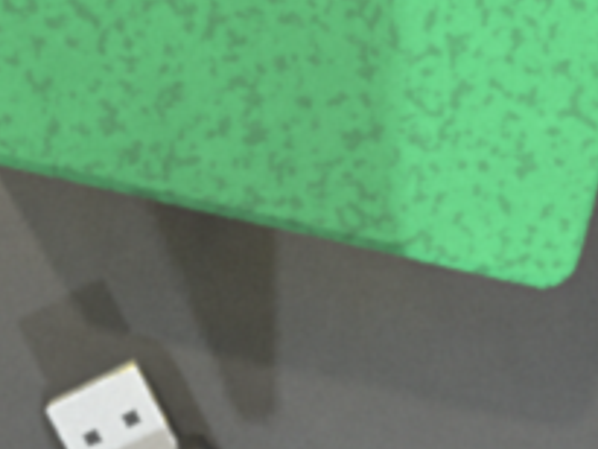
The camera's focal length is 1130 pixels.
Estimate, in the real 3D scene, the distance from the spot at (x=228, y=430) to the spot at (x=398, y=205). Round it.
5 centimeters
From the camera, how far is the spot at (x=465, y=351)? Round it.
15 centimeters
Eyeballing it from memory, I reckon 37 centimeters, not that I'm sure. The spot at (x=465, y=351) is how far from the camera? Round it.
15 centimeters
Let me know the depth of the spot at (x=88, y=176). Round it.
10 centimeters
